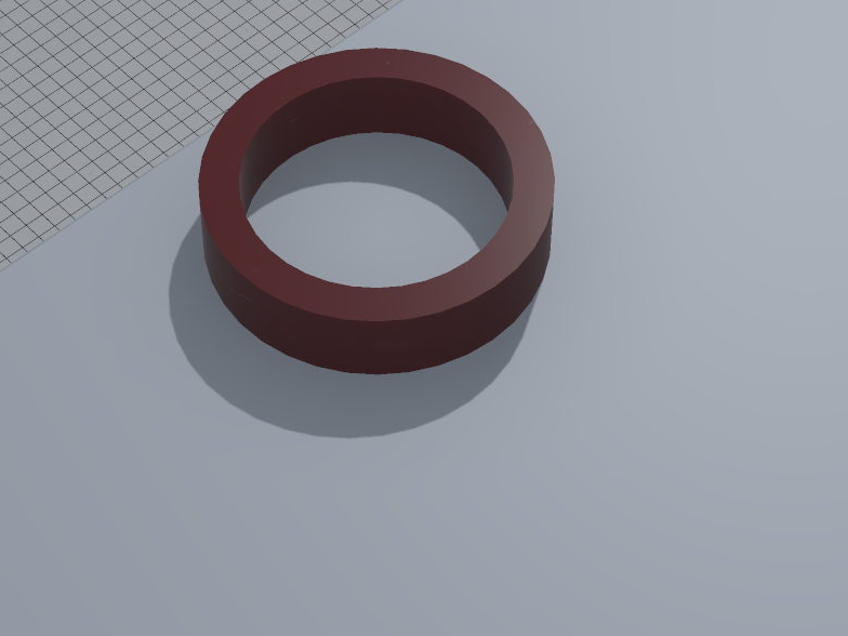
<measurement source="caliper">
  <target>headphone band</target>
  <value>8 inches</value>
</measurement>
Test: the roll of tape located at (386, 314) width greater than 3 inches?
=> Yes.
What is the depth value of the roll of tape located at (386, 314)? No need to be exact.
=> 29 inches.
